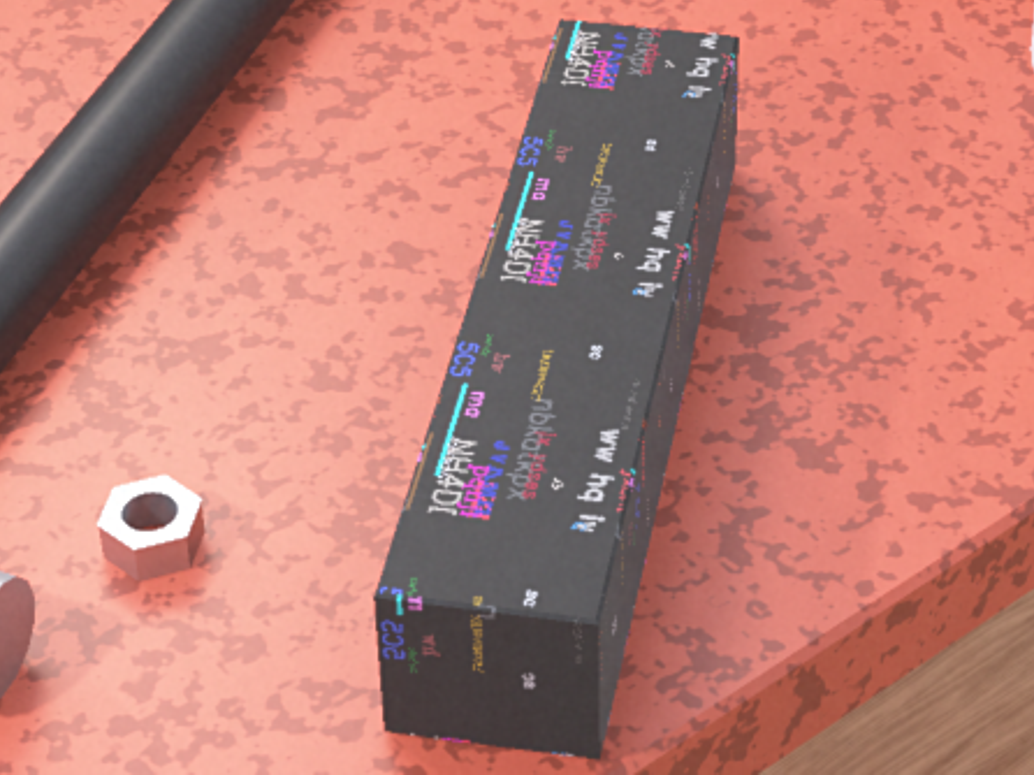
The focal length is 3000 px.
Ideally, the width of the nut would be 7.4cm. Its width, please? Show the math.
Depth ≈ 63.5 cm
Opposite edges: (104, 540), (203, 515)
Span in pixels = sqrt((203 - 104)^2 + (540 - 515)^2) = 102 px
Real span = depth * span in pixels / focal length = 63.5 * 102 / 3000 = 2.2 cm
